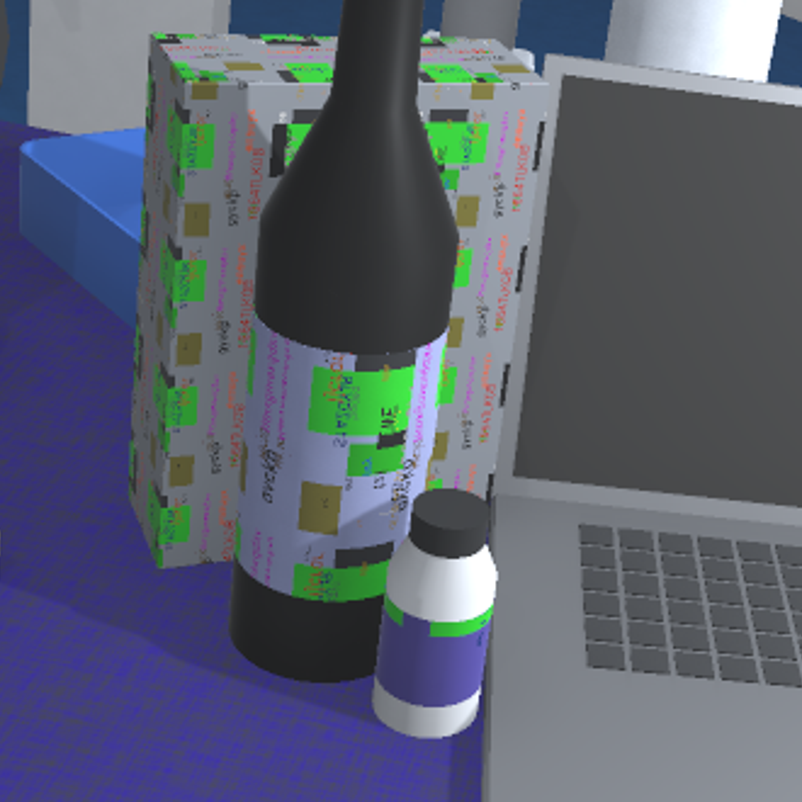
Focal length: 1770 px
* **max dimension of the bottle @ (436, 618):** 9.9cm
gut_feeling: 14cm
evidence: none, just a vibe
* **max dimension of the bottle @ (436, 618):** 9.9cm
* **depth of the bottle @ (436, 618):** 67.6cm
